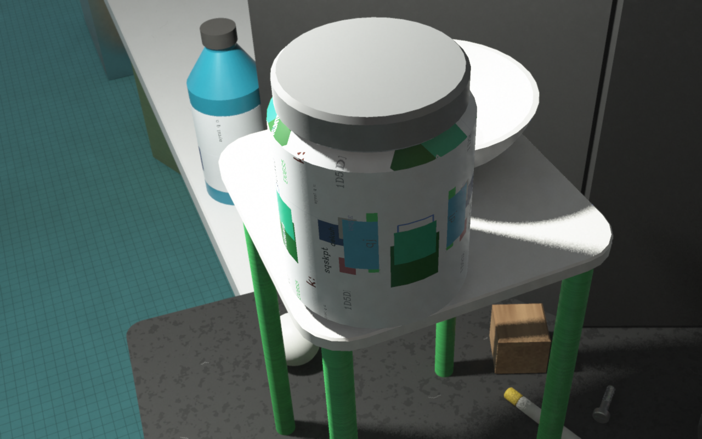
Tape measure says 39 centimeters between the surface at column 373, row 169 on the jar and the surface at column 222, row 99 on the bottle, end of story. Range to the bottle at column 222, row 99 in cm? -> The depth is 63.6 centimetres.
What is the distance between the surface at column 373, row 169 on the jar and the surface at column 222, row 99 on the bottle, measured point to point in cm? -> Straight line: 39 centimetres.
